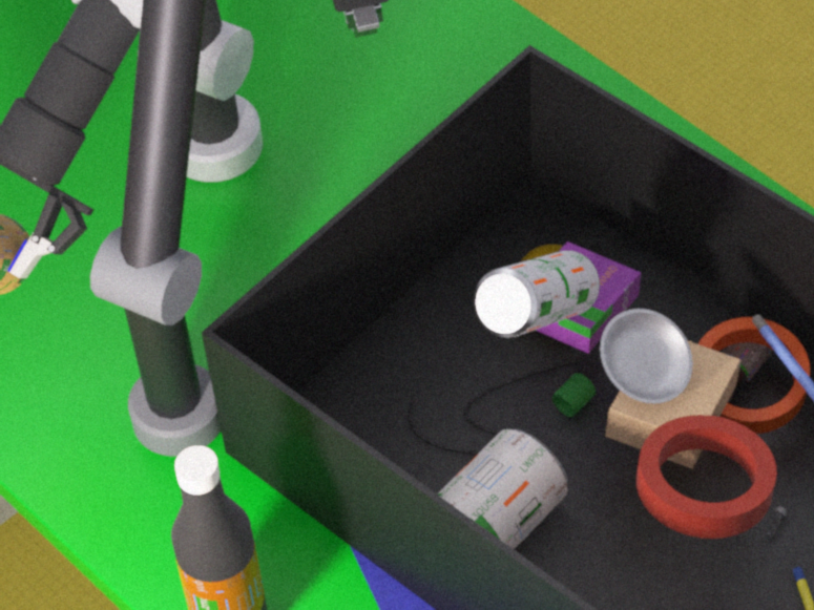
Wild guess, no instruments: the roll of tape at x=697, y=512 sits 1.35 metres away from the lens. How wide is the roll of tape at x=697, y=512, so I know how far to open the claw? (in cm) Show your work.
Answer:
Depth ~ 173.2 cm
Edge pixels: (639, 463), (773, 490)
Apparent span = sqrt((773 - 639)**2 + (490 - 463)**2) = 137 px
Focal length ~ 2280 px
Physical span = depth * apparent span / focal length = 173.2 * 137 / 2280 = 10.4 cm
